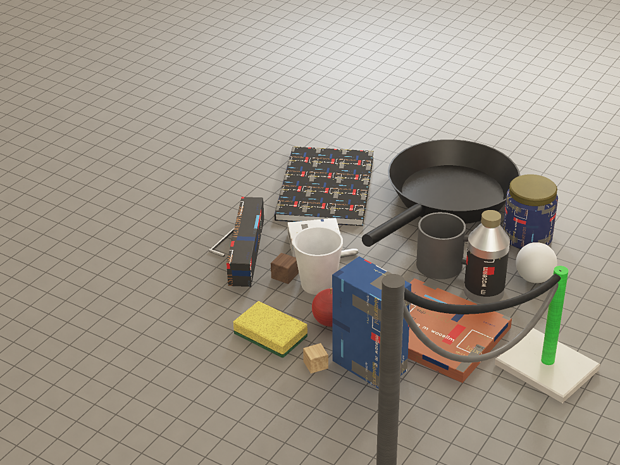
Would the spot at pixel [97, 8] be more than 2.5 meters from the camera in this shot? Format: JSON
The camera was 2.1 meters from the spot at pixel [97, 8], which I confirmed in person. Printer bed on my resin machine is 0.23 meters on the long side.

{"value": false}

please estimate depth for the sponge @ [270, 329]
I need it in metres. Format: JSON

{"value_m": 1.3}

